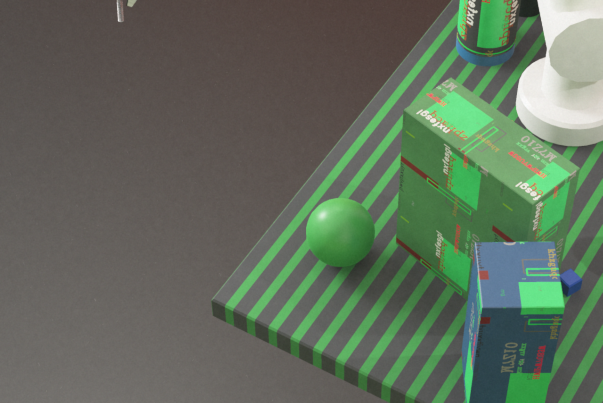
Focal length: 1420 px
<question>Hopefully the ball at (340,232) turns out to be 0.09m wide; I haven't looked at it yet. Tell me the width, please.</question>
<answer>~0.07m</answer>
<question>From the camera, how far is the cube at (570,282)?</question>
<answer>~1.43m</answer>
